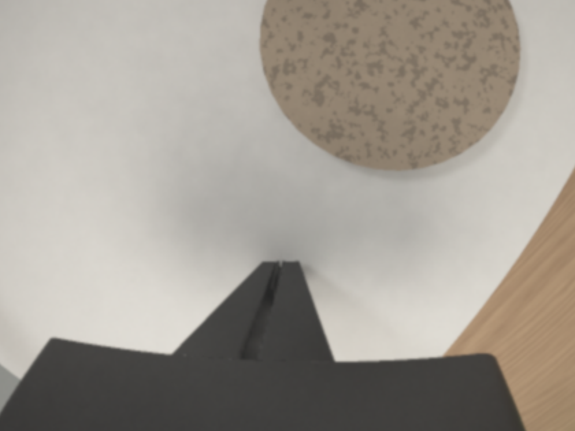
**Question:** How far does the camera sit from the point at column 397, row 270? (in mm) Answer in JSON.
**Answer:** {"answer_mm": 137}

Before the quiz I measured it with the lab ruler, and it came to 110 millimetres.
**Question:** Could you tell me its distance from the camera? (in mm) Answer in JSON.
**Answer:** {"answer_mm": 110}

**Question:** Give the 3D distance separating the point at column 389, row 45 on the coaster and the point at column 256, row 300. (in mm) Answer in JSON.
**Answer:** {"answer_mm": 75}

